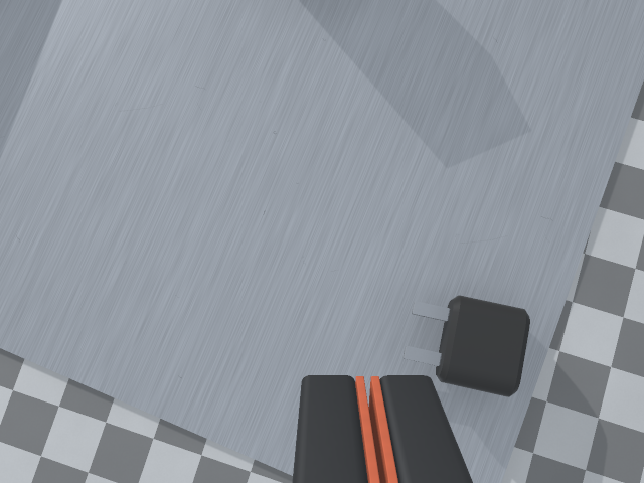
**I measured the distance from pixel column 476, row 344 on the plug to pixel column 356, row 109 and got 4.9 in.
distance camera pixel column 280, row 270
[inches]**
13

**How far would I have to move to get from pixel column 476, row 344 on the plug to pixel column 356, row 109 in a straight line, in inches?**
4.9

